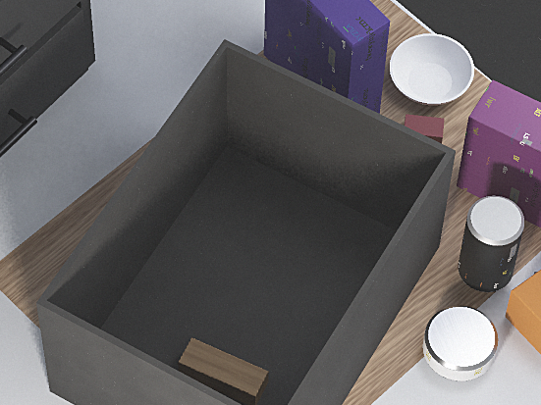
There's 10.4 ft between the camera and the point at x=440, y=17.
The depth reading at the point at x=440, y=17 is 10.4 ft.
